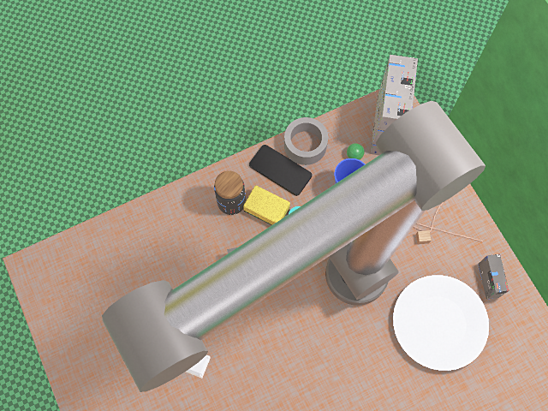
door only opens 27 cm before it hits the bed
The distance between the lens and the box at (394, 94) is 154.4 cm.
